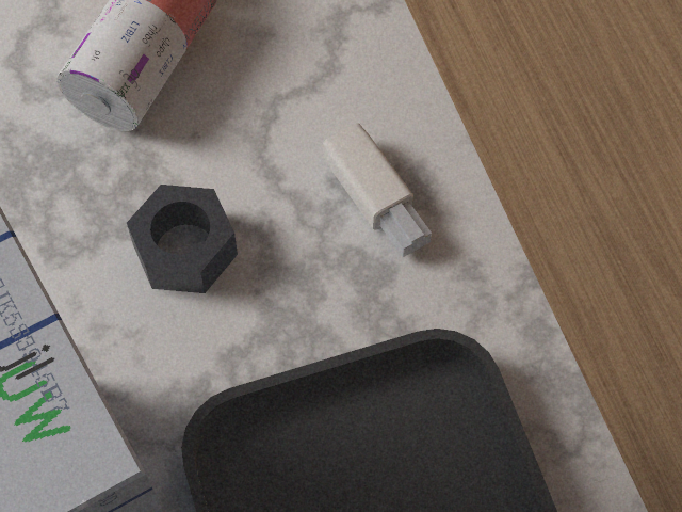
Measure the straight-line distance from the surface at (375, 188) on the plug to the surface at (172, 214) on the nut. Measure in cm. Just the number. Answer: 7.1
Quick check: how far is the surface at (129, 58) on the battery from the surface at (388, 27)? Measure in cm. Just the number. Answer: 10.4
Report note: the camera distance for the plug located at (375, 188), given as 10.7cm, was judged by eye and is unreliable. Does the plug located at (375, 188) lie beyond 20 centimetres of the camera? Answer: Yes
